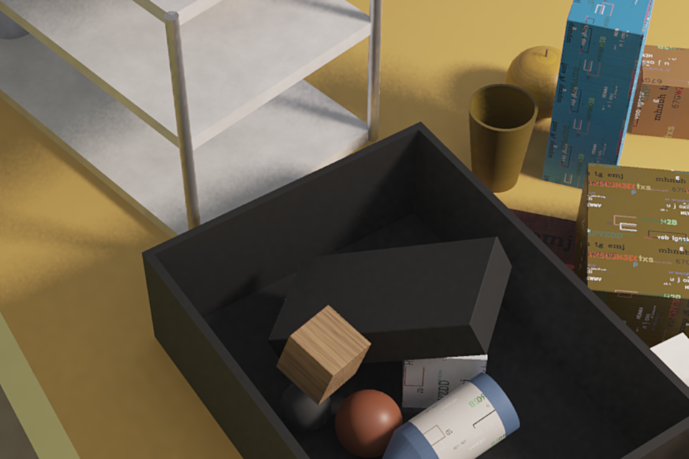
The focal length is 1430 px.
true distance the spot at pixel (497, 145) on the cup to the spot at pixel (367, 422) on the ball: 0.3m.
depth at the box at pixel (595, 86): 1.4m.
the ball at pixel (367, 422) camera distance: 1.2m.
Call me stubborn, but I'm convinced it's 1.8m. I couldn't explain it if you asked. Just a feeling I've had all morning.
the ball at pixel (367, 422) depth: 1.2m.
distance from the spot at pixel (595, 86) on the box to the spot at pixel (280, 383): 0.4m.
